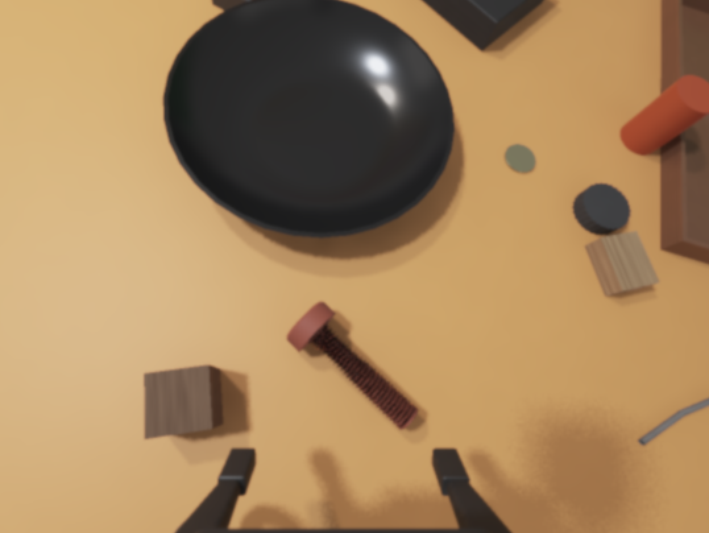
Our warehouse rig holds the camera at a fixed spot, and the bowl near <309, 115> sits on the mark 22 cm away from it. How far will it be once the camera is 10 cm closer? 12 cm
